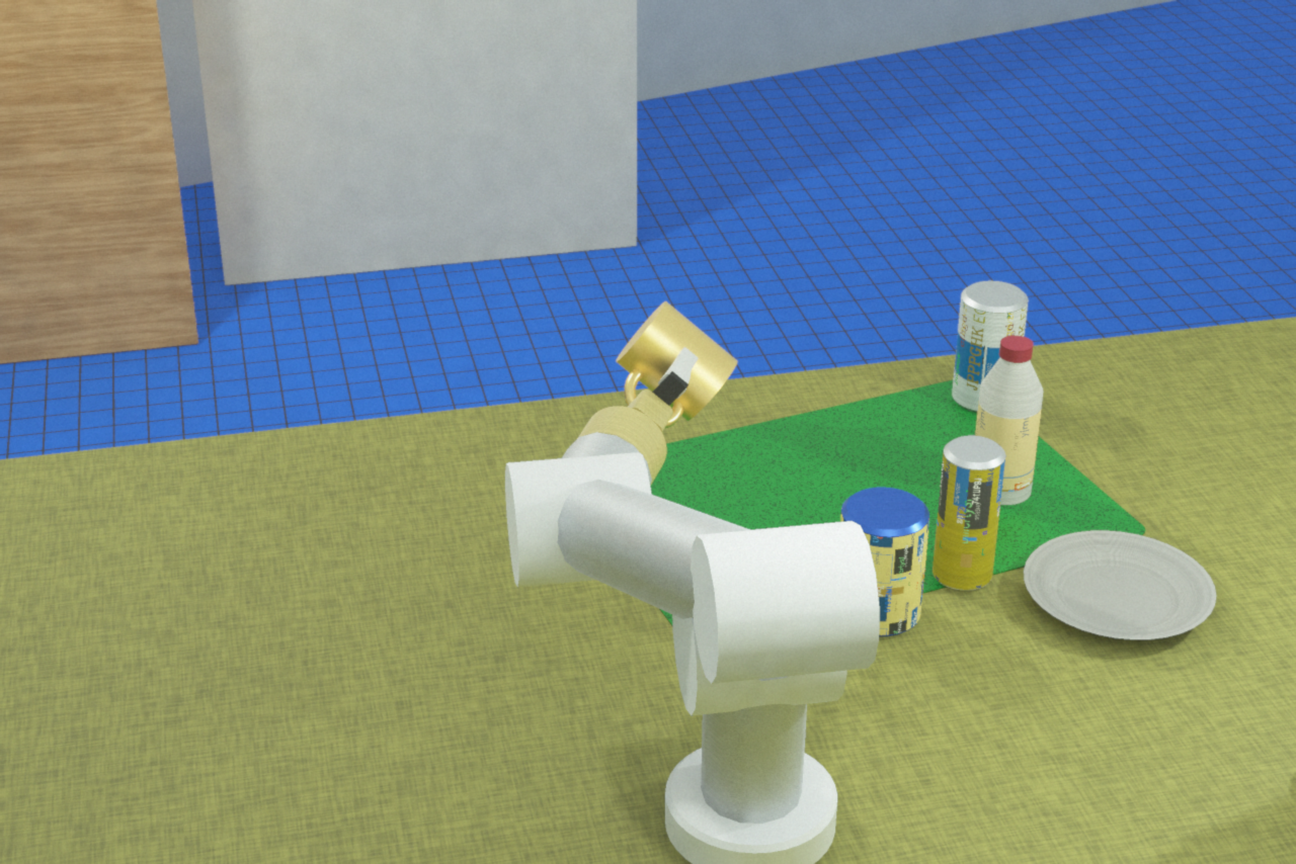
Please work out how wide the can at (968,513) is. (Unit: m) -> 0.05 metres
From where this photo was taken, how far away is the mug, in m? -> 1.76 metres
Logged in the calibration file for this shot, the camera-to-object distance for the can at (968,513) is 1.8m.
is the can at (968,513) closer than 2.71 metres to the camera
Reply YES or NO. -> YES
